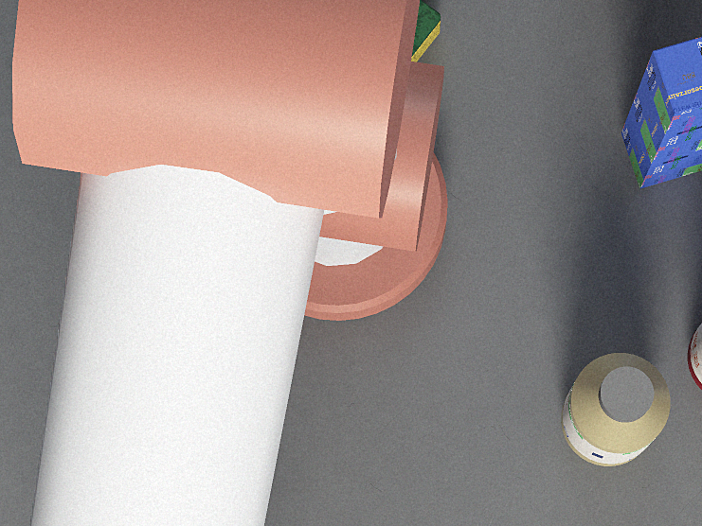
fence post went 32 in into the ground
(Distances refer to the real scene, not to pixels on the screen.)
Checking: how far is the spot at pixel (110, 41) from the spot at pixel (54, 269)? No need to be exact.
29 in
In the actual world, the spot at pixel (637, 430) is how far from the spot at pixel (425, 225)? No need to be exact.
7 in
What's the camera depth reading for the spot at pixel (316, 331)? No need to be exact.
54 in
